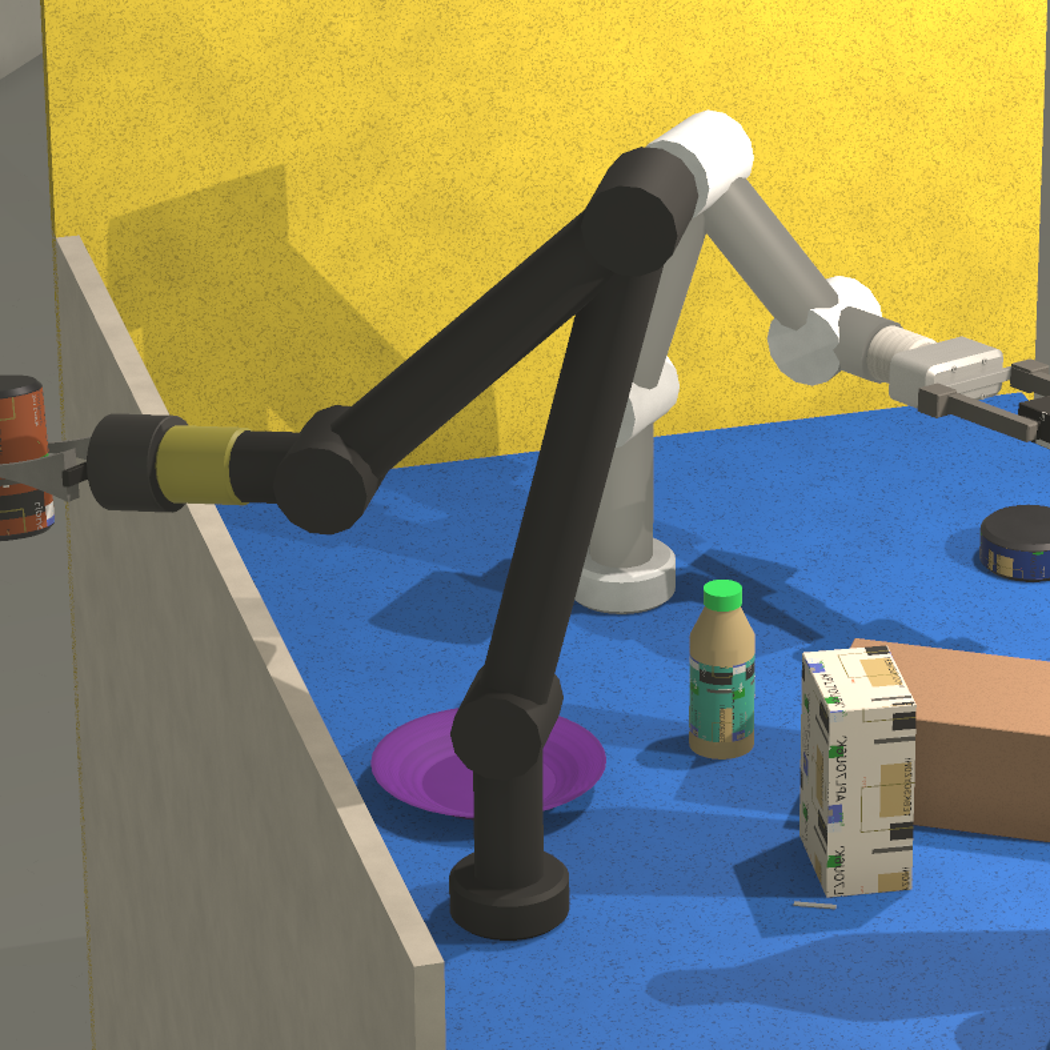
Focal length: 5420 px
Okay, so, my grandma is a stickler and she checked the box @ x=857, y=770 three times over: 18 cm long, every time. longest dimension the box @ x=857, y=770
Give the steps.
Real size: about 18.0 cm (your figure)
There's nothing to calculate: the length is 18.0 cm.
